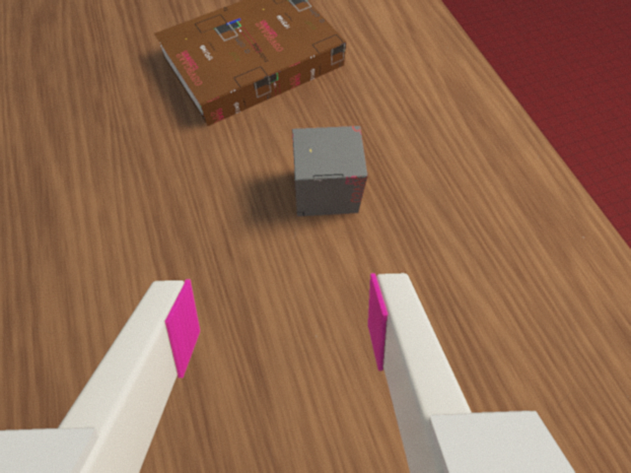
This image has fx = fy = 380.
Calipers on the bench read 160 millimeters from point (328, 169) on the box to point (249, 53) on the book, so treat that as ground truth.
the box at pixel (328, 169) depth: 258 millimeters
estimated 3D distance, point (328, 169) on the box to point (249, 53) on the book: 160 millimeters
